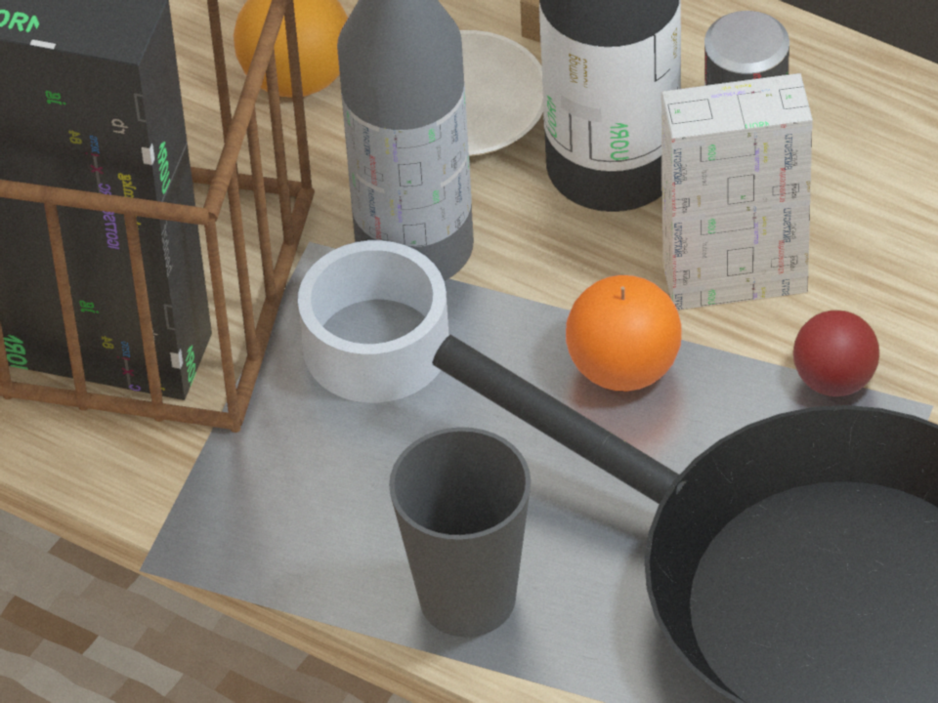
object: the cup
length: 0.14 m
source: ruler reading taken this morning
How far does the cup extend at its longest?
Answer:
0.14 m
